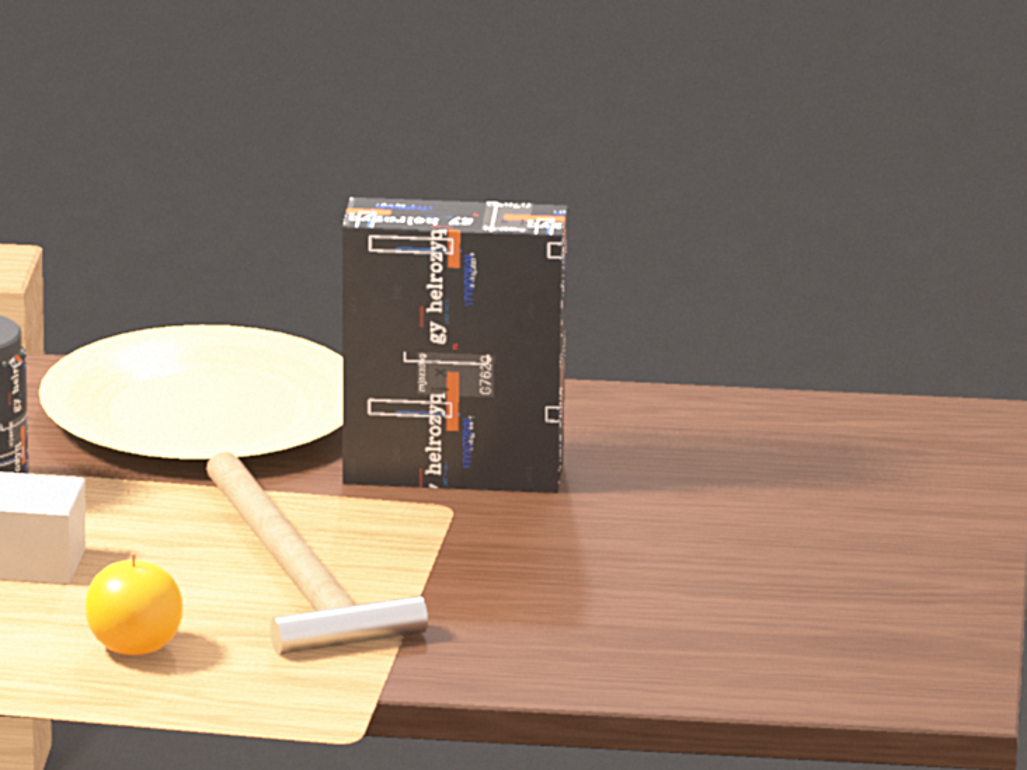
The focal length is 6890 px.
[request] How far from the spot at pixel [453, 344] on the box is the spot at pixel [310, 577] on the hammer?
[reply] around 0.8 ft
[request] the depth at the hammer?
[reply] around 16.3 ft
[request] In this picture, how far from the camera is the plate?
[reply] around 17.5 ft
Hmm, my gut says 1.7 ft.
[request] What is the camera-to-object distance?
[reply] around 17.5 ft
